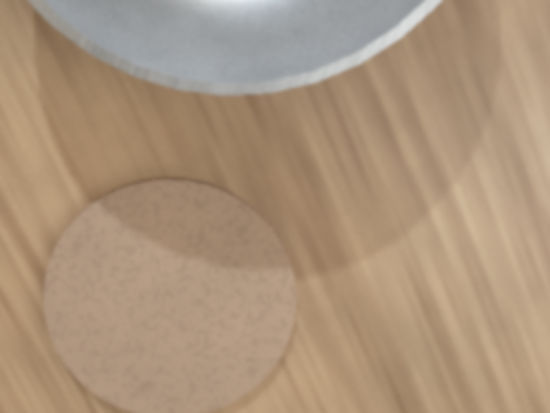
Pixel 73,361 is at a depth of 276 millimeters.
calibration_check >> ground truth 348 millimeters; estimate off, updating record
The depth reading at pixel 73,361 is 348 millimeters.
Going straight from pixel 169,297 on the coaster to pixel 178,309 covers 7 millimeters.
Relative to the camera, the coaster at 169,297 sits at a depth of 345 millimeters.
